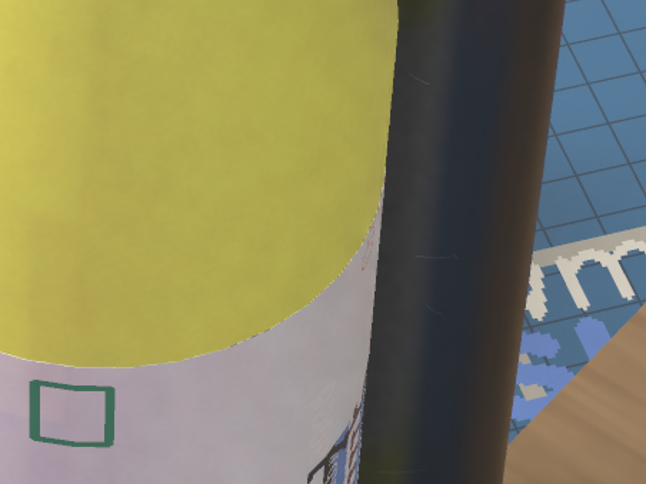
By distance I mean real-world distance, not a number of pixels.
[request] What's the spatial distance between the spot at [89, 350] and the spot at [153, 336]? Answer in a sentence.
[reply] Between the spot at [89, 350] and the spot at [153, 336], the distance is 0.7 cm.
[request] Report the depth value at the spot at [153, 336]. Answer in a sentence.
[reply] The depth of the spot at [153, 336] is 44.5 cm.
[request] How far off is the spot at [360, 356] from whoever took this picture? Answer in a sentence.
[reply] The spot at [360, 356] sits 47.9 cm from the camera.
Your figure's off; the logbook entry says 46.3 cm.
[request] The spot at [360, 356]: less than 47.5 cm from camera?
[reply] Yep.
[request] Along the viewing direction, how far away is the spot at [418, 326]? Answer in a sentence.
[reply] The distance from the camera to the spot at [418, 326] is 49.2 cm.
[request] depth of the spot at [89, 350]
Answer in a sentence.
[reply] The range from the camera to the spot at [89, 350] is 43 cm.
